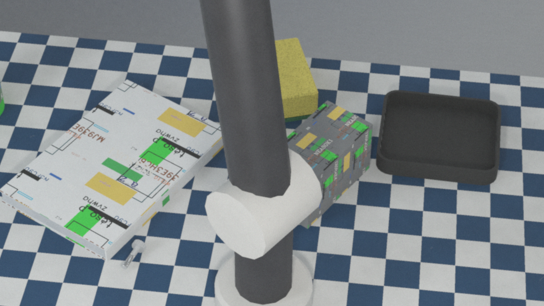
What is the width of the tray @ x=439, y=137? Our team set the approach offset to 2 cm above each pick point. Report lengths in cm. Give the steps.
Depth ~ 148.0 cm
Edges: (379, 130), (499, 144)
Span in the image = sqrt((499 - 379)**2 + (144 - 130)**2) = 121 px
Focal length ~ 1290 px
Actual span = depth * span in the image / focal length = 148.0 * 121 / 1290 = 13.9 cm
